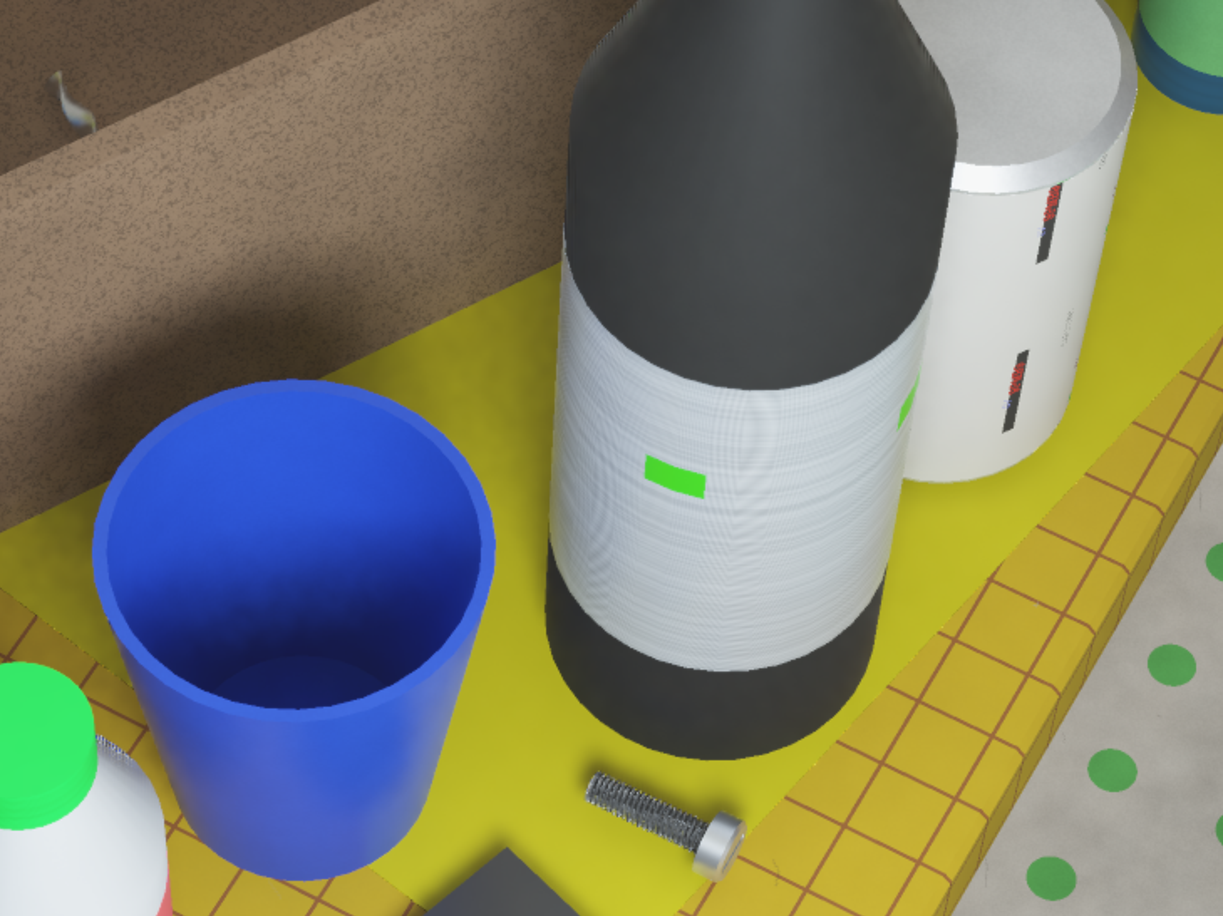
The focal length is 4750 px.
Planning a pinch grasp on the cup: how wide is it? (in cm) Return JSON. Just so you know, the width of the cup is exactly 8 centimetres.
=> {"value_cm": 8}
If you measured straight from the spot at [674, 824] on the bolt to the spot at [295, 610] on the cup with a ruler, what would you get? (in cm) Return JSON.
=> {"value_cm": 9.8}
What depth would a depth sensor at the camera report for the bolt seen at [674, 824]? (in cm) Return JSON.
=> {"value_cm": 104.6}
